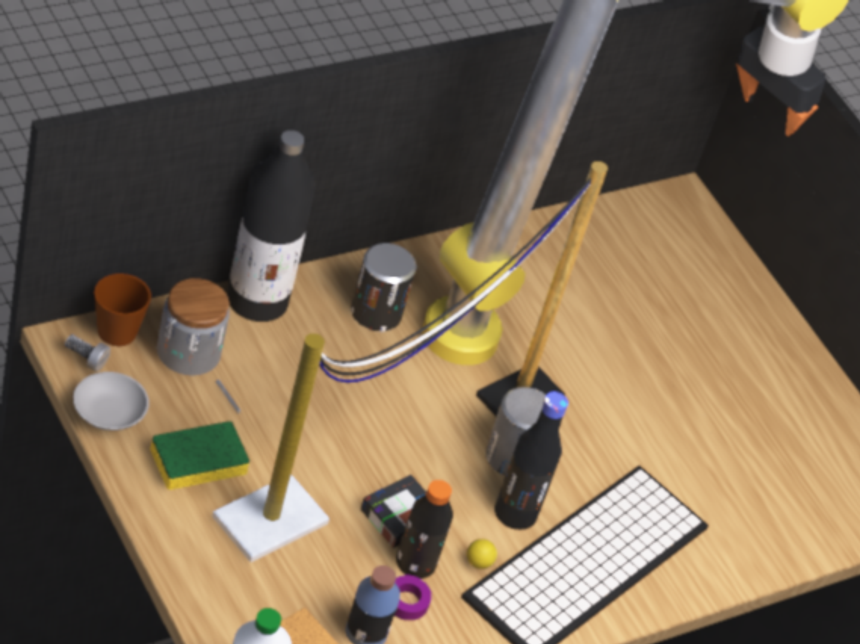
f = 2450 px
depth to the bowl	3.25 m.
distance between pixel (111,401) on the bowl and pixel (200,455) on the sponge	0.16 m.
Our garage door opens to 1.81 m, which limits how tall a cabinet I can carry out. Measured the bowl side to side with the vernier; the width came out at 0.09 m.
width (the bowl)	0.09 m.
